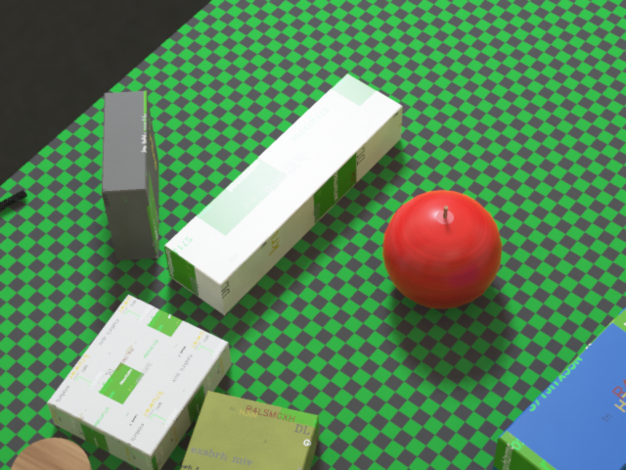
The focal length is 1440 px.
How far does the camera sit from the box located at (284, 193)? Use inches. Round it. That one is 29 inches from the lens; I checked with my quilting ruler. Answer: 29 inches
